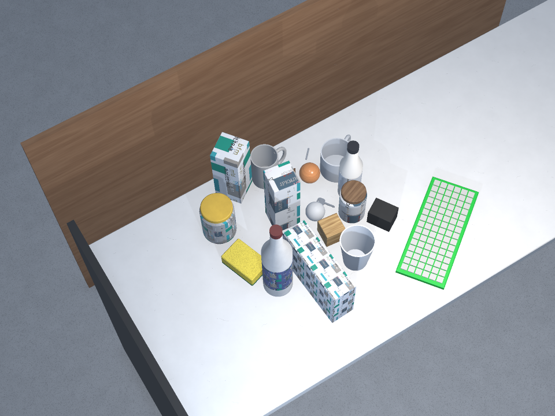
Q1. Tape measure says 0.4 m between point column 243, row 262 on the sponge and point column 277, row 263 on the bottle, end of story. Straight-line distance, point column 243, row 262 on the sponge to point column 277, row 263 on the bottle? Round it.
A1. The stated value is 0.4 m.

